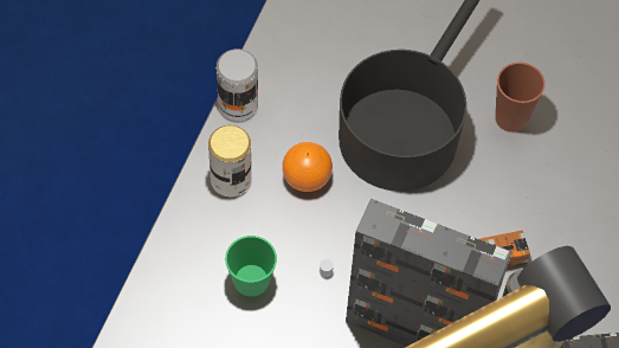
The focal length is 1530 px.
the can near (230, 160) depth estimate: 2.35 m
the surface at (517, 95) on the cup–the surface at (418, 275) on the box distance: 0.52 m
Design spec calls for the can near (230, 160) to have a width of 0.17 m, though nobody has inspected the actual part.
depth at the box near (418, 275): 2.12 m
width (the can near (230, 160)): 0.06 m
